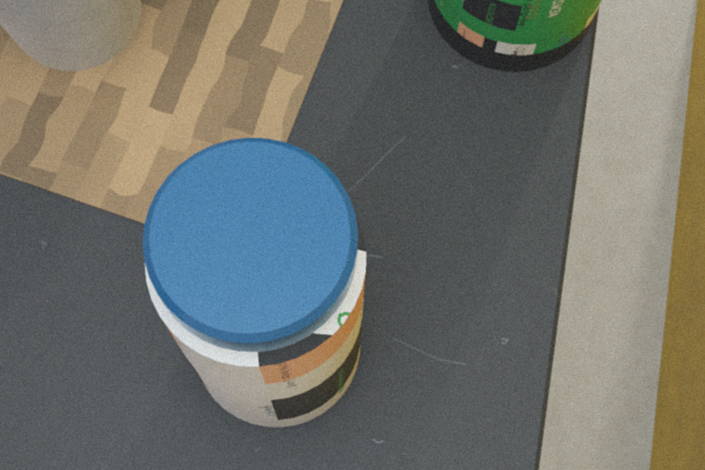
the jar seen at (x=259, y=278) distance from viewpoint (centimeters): 28.7
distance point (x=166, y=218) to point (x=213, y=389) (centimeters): 9.1
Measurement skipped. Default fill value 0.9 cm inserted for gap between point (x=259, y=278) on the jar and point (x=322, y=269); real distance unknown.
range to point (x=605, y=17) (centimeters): 116.5
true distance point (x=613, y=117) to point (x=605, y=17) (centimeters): 11.1
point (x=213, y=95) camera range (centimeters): 45.1
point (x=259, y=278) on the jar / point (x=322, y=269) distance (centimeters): 1.6
